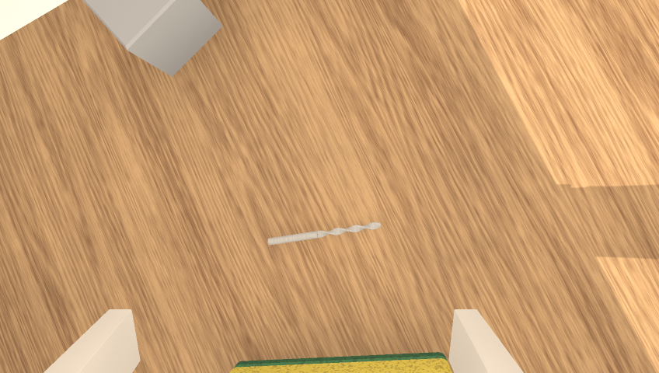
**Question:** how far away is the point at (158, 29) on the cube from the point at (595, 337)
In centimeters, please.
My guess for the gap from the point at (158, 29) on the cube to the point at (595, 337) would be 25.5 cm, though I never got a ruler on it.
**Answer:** I get 24.3 cm.

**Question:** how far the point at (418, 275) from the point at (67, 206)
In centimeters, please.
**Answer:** 19.3 cm

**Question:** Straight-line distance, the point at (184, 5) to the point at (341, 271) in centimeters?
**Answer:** The distance is about 14.4 cm.

